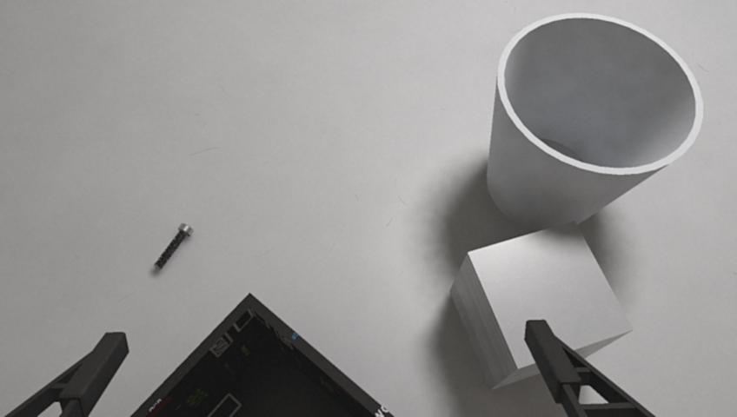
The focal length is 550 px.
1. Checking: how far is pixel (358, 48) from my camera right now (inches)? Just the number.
14.3
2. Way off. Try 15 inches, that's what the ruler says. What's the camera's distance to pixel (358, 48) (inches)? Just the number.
15
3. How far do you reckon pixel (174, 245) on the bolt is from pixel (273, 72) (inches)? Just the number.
5.4
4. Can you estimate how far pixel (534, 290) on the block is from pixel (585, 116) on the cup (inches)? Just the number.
5
